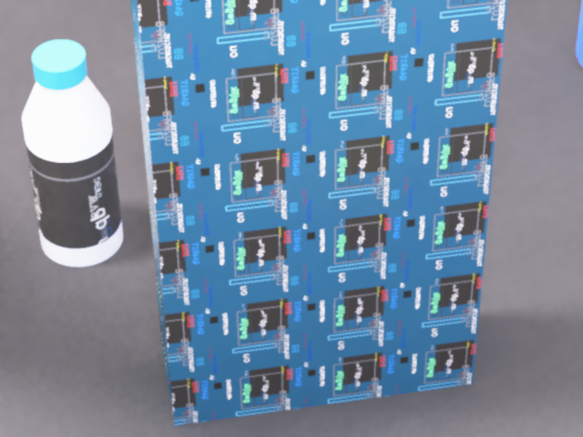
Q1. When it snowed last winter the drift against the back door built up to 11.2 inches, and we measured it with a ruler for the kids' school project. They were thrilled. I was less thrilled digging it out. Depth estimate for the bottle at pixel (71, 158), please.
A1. 39.5 inches

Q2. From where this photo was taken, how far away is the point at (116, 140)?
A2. 45.3 inches

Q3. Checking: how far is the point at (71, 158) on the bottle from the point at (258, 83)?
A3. 8.8 inches

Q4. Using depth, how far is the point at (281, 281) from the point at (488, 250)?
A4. 8.2 inches

